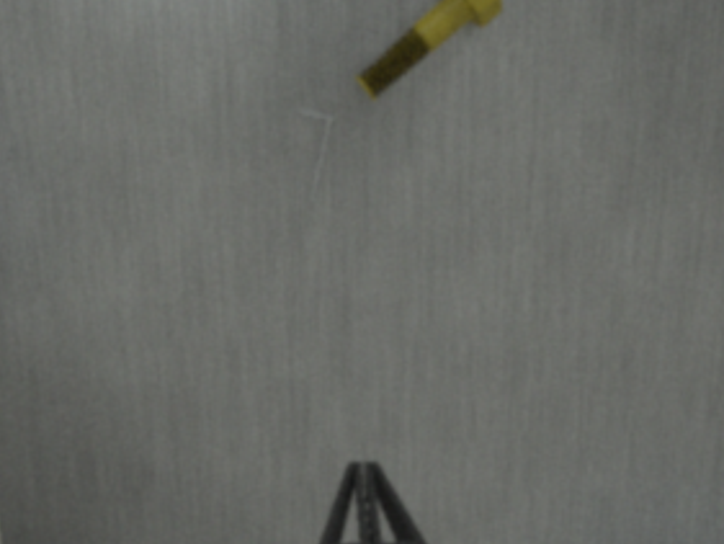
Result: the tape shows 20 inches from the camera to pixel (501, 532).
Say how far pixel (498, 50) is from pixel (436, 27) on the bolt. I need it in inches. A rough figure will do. Approximately 2 inches
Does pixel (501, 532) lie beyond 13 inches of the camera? Yep
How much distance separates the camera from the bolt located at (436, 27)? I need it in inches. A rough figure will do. Approximately 15 inches
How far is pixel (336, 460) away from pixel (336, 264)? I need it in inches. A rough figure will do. Approximately 6 inches
